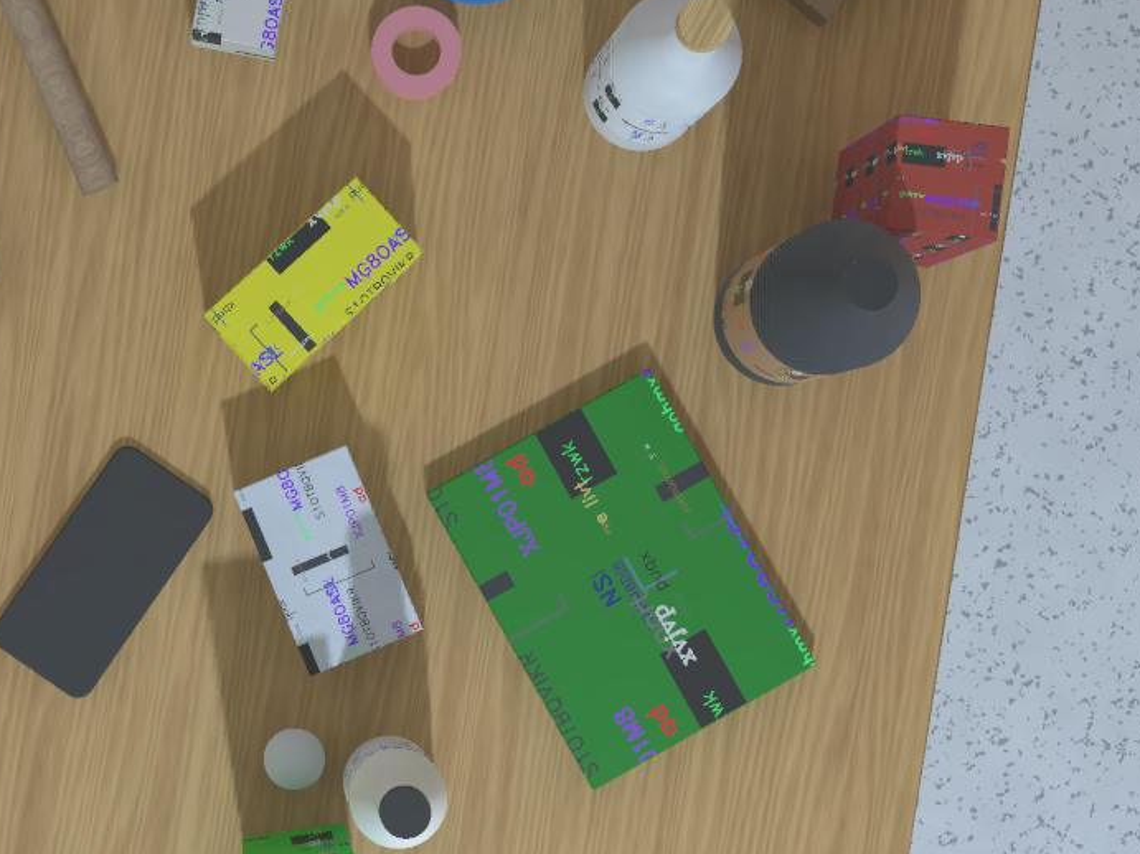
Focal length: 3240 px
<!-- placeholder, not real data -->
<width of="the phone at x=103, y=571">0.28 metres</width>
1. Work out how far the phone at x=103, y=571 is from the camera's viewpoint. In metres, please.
2.11
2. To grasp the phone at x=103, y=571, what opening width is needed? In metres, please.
0.08
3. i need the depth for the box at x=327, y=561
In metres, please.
2.05
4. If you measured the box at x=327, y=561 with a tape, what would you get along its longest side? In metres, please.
0.13
